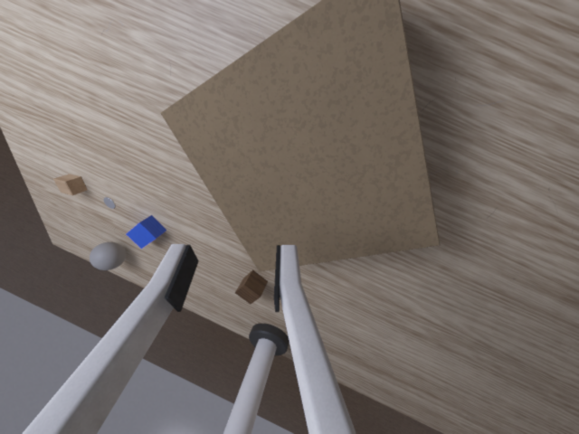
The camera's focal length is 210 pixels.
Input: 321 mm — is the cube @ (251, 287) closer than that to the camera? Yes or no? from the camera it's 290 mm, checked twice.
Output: Yes
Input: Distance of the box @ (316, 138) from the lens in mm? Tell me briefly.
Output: Measured from the camera, the box @ (316, 138) is 134 mm away.
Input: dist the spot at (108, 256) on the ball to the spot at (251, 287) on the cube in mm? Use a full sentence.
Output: The direct distance between the spot at (108, 256) on the ball and the spot at (251, 287) on the cube works out to 239 mm.
